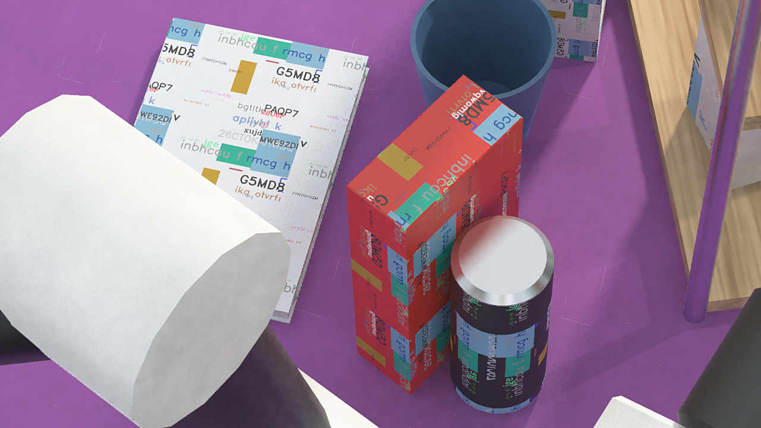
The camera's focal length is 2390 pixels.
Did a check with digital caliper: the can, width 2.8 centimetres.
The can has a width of 2.8 centimetres.
